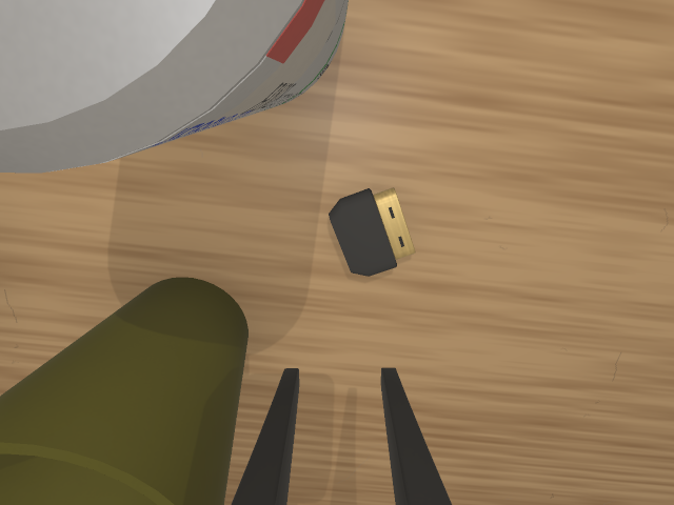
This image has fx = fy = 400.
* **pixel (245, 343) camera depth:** 6.7 inches.
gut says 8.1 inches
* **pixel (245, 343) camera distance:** 6.7 inches.
